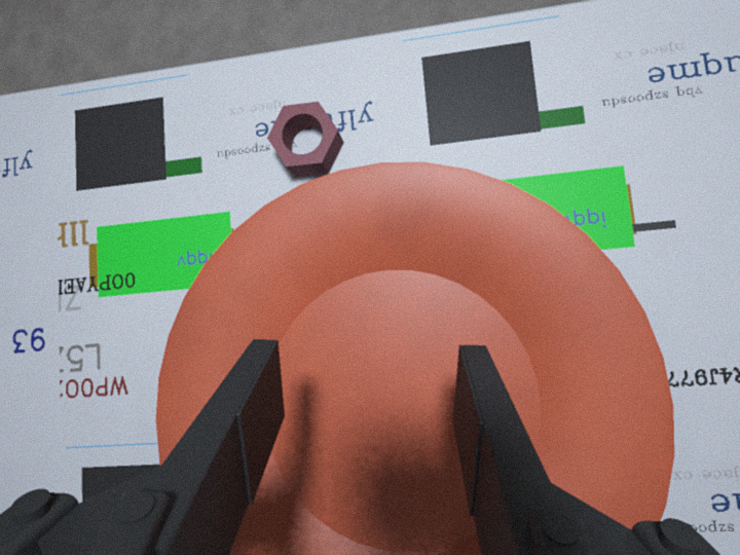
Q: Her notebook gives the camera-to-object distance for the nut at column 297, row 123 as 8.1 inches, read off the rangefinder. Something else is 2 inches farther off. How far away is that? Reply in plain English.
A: Going by the figure you gave, it's 10.1 inches.
